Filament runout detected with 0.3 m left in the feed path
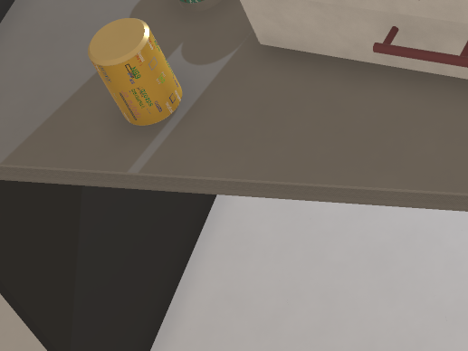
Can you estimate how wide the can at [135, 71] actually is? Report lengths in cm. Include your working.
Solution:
Distance from the camera ~ 136.2 cm
Edges: (107, 87), (164, 56)
Size in pixels = sqrt((164 - 107)**2 + (87 - 56)**2) = 65 px
Focal length ~ 1210 px
Physical size = distance from the camera * size in pixels / focal length = 136.2 * 65 / 1210 = 7.3 cm
